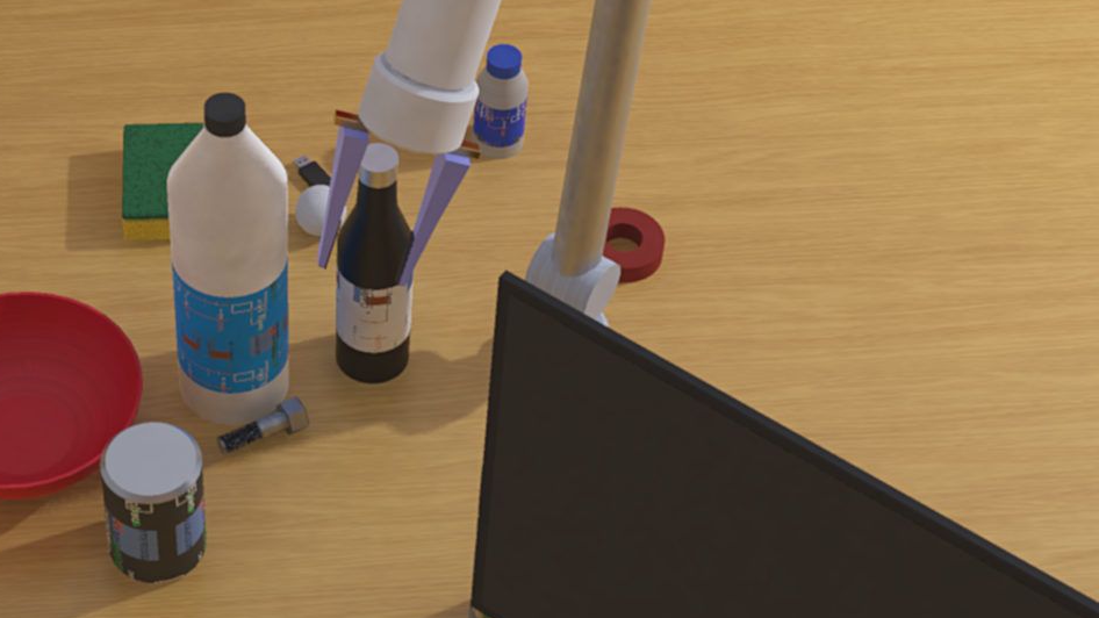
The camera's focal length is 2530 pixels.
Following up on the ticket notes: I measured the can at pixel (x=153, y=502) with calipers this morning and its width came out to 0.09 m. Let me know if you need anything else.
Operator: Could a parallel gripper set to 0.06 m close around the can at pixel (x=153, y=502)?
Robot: No.
